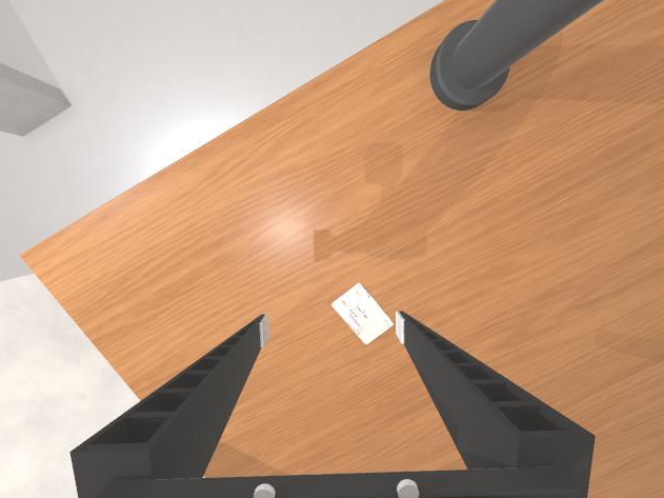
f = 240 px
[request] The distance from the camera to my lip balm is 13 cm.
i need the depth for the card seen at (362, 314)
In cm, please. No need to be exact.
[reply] 35 cm
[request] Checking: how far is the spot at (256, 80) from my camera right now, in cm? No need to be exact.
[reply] 103 cm
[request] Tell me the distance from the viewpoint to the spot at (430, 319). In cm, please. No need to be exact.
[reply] 36 cm
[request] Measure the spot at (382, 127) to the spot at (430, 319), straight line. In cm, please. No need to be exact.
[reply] 28 cm
